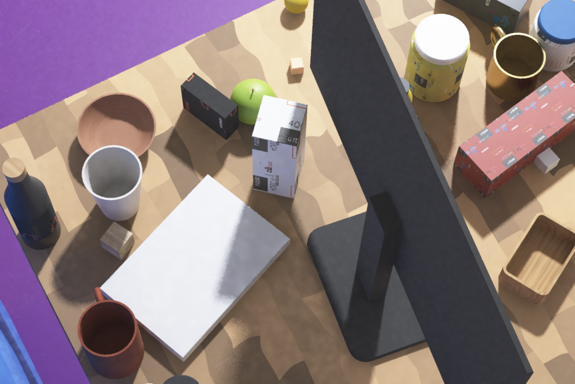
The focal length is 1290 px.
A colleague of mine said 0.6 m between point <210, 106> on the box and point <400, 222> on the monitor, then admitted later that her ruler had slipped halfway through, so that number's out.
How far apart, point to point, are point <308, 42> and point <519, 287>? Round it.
0.5 m

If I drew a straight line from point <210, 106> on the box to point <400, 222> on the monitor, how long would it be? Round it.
0.4 m

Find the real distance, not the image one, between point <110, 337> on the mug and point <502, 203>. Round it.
0.6 m

